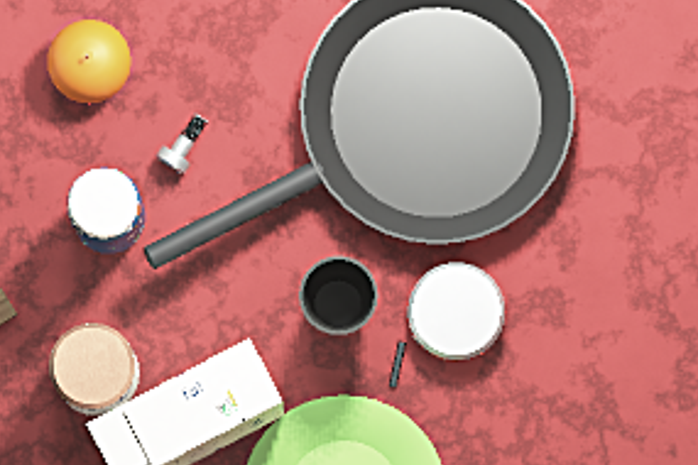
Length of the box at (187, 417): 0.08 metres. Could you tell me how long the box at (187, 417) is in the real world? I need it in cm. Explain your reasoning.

True span = 8.0 cm (as stated)
There's nothing to calculate: the length is 8.0 cm.
